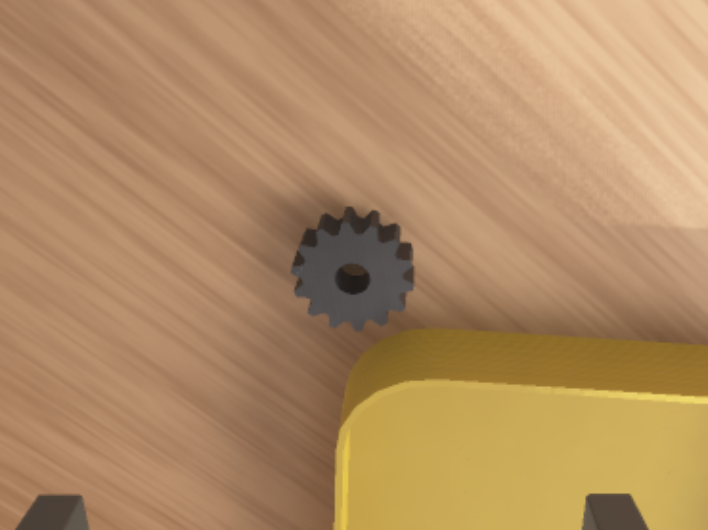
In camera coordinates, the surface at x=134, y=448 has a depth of 27 cm.
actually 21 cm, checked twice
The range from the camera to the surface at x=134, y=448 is 21 cm.
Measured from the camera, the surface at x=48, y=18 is 15 cm away.
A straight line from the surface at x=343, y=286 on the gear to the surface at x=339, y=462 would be 4 cm long.
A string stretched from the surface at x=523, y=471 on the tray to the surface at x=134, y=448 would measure 11 cm.
